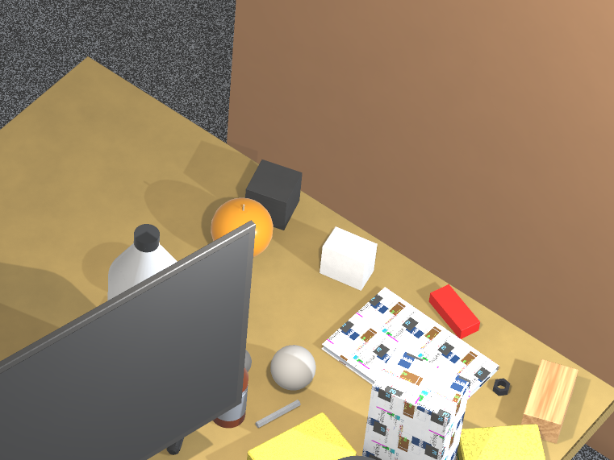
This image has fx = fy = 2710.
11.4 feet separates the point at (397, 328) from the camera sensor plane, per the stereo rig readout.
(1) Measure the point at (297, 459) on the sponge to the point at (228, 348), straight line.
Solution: 0.8 feet
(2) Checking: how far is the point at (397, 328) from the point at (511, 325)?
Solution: 0.5 feet
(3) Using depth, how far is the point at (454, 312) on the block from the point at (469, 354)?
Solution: 0.2 feet
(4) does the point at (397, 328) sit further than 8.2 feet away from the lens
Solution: yes
